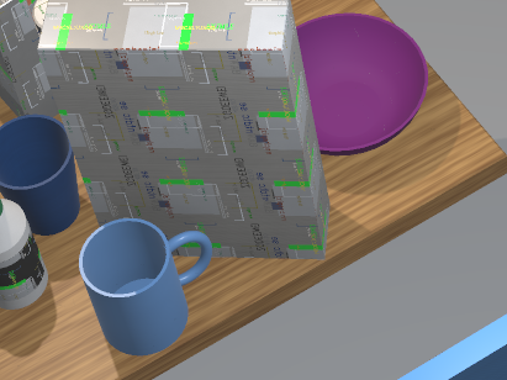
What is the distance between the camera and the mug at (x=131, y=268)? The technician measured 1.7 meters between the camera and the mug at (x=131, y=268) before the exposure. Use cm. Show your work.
Distance from the camera ≈ 170.0 cm (as stated)
Answer: 170.0 cm
